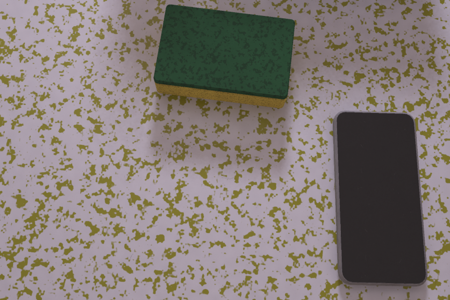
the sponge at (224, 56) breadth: 7.8 cm
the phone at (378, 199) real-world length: 14.6 cm
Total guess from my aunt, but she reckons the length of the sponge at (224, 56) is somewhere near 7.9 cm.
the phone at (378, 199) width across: 7.1 cm
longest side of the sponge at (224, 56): 11.2 cm
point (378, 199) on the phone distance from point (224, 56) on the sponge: 17.6 cm
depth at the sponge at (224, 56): 43.9 cm
